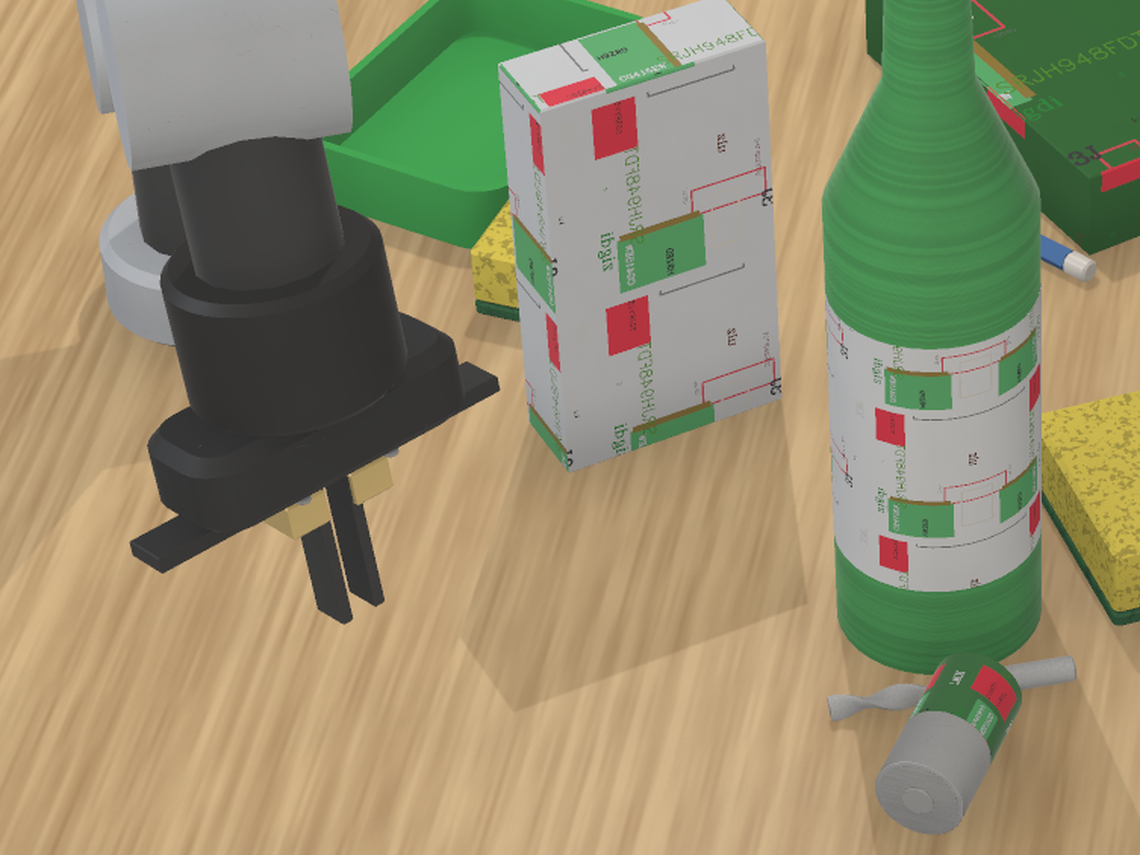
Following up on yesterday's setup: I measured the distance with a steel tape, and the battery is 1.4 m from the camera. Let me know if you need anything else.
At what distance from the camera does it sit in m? 1.4
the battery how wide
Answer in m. 0.03
